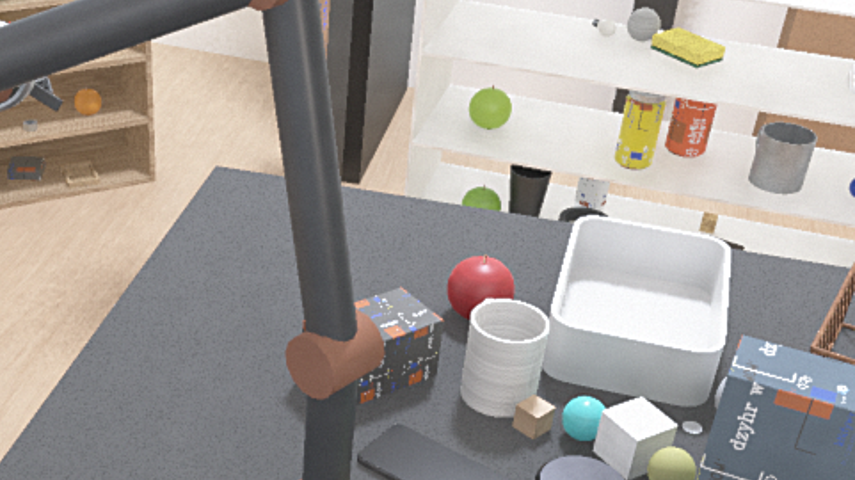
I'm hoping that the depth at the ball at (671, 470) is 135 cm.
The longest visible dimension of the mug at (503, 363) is 11.6 cm.
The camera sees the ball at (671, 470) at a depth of 111.1 cm.
